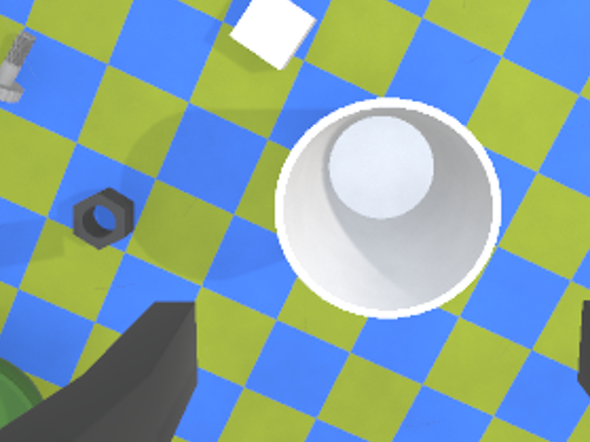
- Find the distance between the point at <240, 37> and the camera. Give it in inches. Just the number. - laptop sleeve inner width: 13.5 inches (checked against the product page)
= 10.9
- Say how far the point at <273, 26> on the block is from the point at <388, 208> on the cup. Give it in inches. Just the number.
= 4.2
